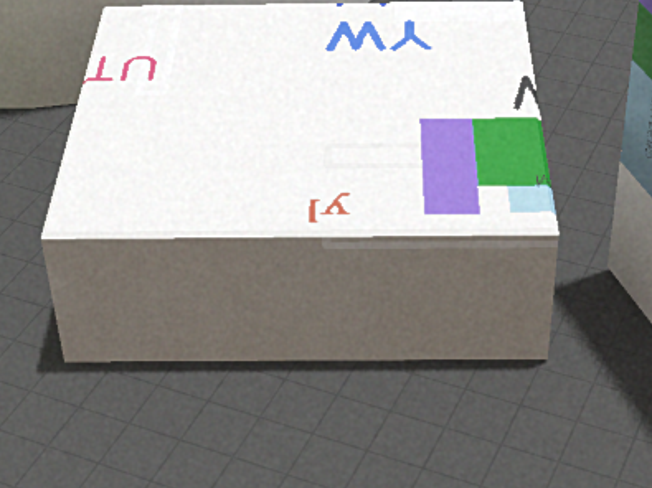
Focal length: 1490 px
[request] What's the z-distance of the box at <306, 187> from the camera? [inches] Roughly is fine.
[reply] ~10in.
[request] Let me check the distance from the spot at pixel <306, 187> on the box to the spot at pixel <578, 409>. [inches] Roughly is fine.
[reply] ~2in.
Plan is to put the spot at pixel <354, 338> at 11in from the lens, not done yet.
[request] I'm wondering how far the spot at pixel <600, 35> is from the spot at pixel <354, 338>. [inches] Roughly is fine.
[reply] ~5in.
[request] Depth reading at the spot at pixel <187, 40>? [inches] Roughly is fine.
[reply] ~11in.
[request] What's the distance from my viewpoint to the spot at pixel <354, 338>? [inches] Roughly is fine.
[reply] ~10in.
